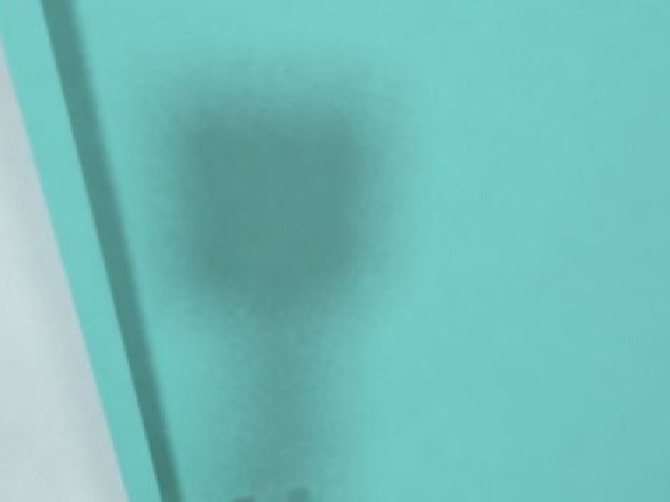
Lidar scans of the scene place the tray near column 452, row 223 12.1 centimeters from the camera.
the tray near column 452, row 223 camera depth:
12.1 centimeters.
